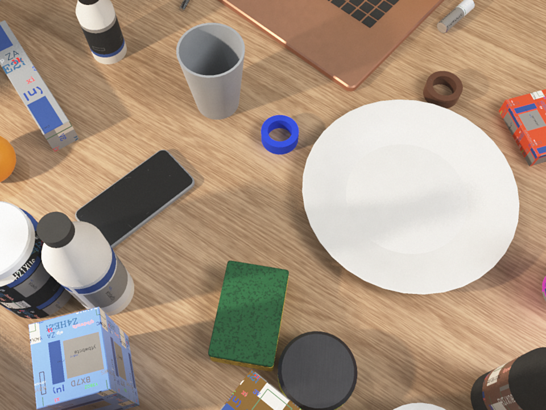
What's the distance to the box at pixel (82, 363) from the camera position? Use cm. 54.3 centimetres
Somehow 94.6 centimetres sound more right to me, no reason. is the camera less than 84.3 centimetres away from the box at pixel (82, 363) yes
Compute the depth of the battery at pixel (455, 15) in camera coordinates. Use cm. 85.9 centimetres
